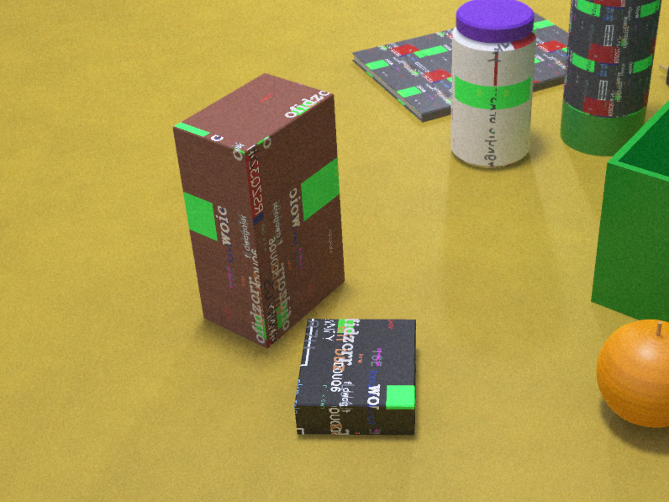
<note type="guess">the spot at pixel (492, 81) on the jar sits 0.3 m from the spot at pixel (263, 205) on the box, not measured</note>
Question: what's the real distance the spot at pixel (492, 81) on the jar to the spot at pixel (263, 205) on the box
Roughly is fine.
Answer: 0.28 m

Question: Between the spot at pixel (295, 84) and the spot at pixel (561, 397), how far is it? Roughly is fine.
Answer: 0.28 m

